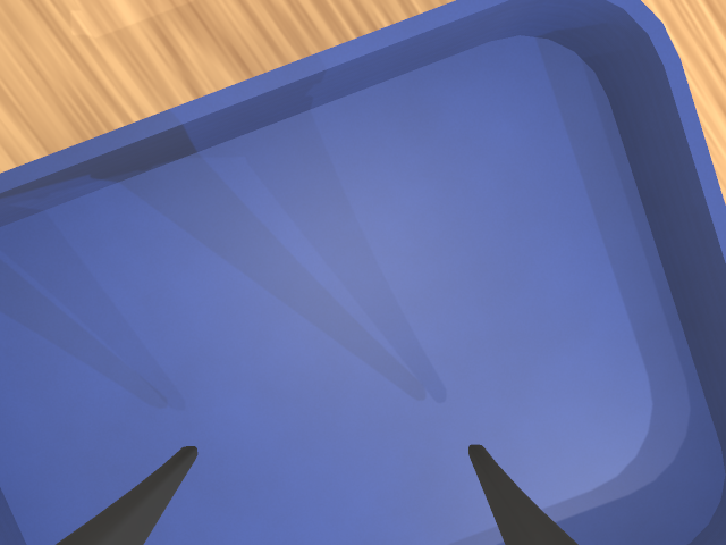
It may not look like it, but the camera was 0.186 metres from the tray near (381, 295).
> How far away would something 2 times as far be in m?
That comes to 0.372 metres.
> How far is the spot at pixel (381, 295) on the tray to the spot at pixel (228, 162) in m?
0.089 metres
